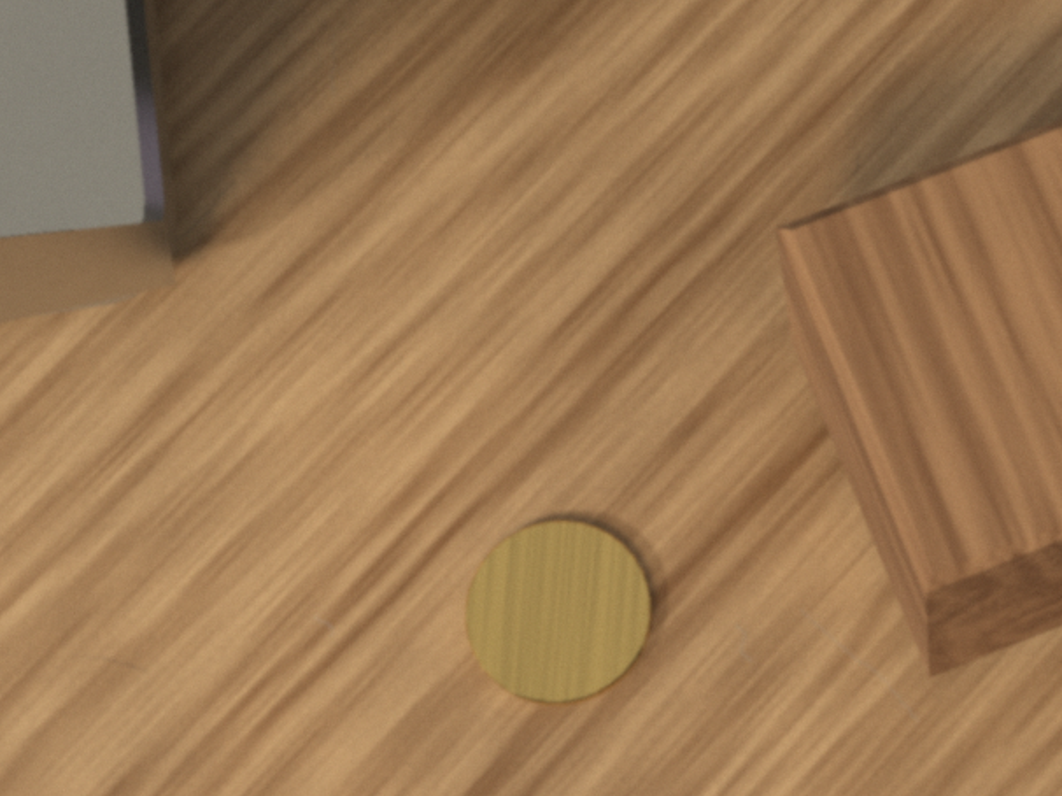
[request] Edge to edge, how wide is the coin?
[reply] I'd estimate 22 mm.
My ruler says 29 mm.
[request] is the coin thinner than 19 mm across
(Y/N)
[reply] N
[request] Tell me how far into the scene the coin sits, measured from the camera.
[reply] It's 581 mm away.
